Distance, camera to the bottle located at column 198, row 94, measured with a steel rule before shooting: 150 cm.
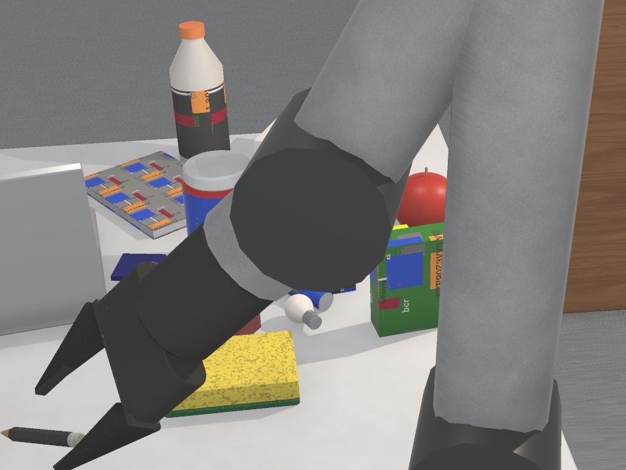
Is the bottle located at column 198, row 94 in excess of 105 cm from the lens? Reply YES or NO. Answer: YES
